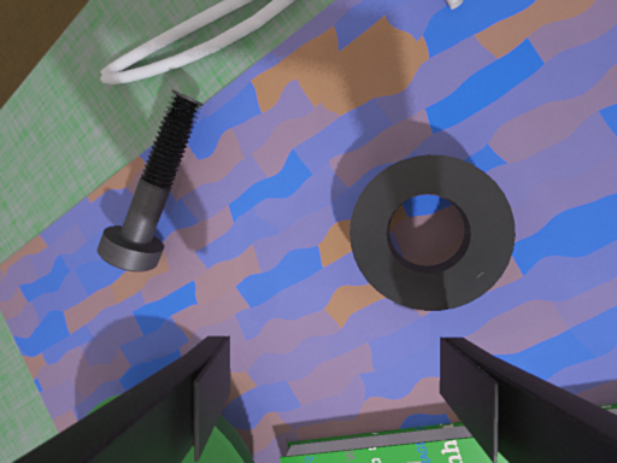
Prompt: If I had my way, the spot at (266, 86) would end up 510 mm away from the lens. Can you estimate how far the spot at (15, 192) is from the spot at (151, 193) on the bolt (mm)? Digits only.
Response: 129

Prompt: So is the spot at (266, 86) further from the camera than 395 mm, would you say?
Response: no

